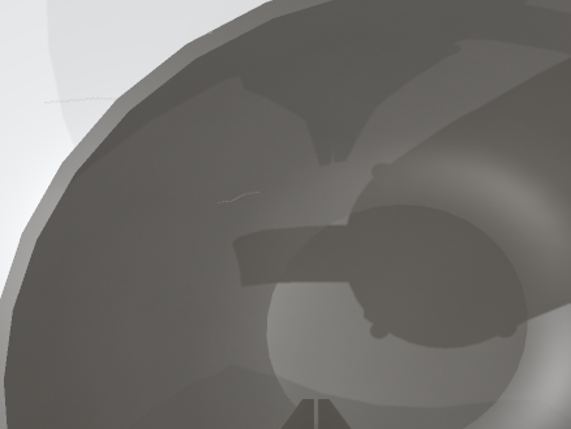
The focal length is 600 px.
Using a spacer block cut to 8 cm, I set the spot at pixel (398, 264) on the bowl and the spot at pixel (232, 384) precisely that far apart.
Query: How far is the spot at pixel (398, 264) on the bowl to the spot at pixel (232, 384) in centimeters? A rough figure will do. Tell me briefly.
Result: Using the given value, 8 cm.
